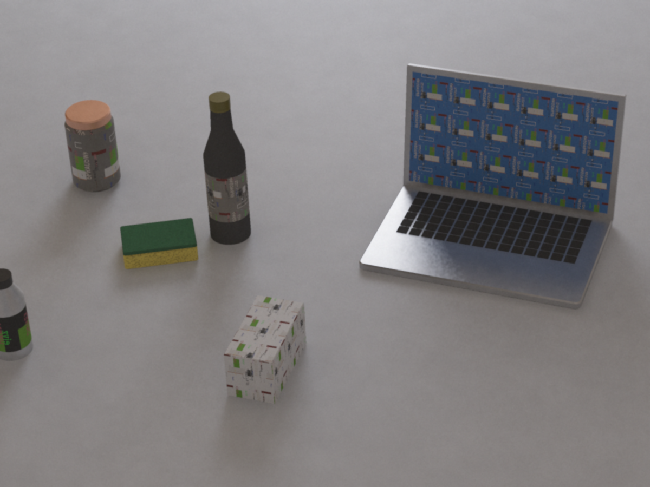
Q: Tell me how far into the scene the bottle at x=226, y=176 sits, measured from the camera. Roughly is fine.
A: about 2.3 m
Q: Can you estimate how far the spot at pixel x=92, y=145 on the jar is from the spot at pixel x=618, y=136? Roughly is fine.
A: about 0.8 m
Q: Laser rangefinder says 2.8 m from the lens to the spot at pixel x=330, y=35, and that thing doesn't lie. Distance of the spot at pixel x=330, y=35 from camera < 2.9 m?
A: yes
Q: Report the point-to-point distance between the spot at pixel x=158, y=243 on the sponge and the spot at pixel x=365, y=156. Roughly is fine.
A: about 0.4 m
